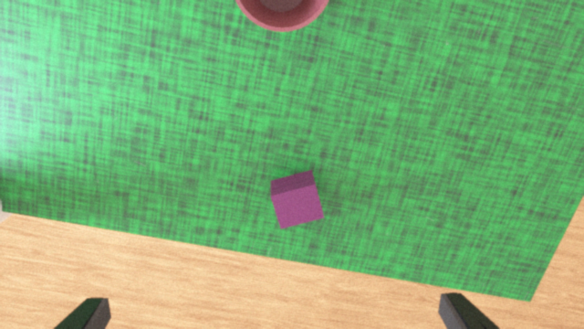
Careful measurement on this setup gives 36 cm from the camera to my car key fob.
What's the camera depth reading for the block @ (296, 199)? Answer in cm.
40.6 cm
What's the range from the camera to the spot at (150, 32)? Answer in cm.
38.6 cm
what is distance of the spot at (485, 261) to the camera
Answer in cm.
48.7 cm
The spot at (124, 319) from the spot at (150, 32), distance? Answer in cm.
140.5 cm
